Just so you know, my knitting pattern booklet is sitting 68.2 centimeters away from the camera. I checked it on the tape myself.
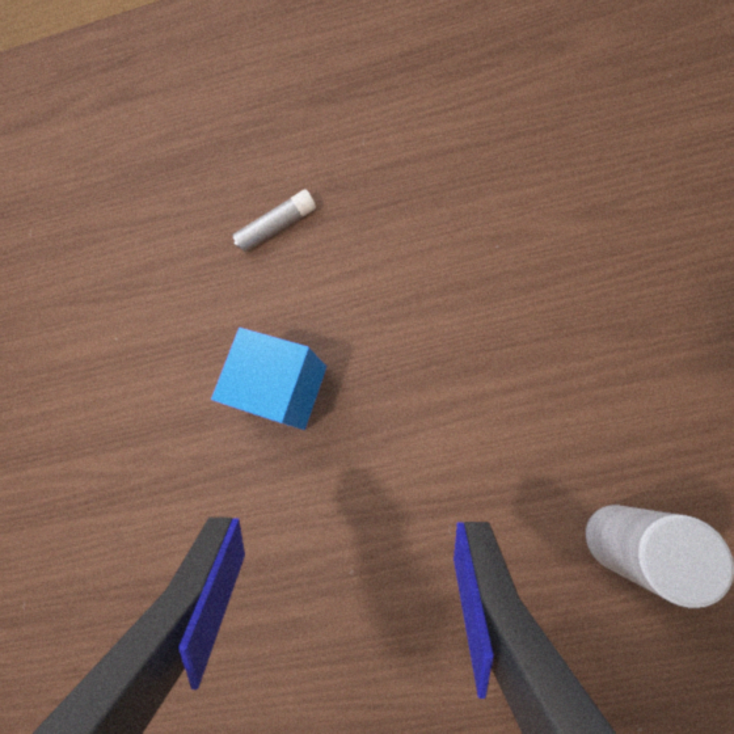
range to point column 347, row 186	23.3 centimeters.
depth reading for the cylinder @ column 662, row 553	12.9 centimeters.
